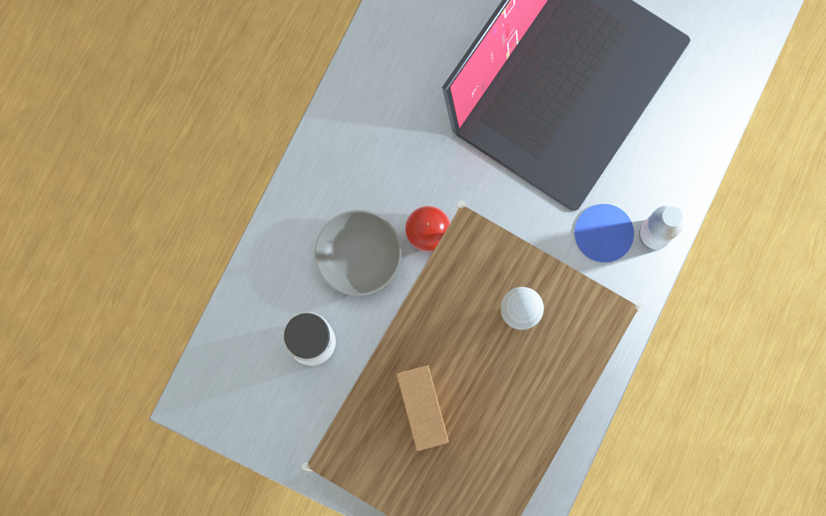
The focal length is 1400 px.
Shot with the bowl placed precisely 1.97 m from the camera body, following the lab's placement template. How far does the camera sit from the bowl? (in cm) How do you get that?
Distance ~ 197.0 cm (your figure)
Answer: 197.0 cm
